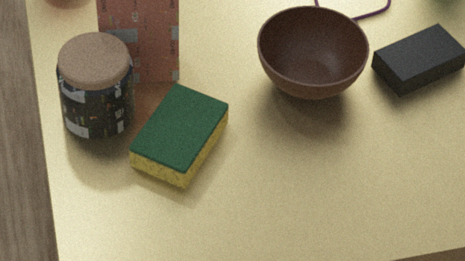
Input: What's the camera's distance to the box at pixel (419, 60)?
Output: About 1.24m.
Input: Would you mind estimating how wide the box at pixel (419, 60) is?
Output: About 0.07m.
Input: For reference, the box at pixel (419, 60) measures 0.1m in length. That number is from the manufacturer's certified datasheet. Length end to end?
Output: 0.1m.
